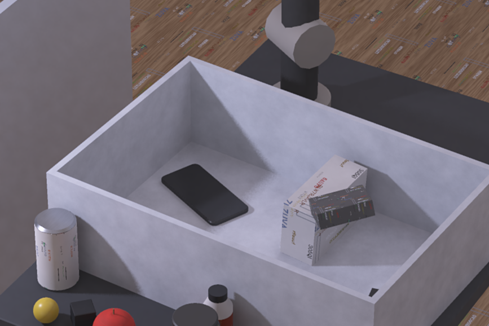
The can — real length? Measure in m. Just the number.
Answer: 0.13
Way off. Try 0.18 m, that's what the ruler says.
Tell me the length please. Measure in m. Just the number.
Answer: 0.18
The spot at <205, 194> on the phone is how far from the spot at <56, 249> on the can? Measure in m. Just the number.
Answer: 0.47
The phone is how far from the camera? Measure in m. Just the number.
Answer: 5.52
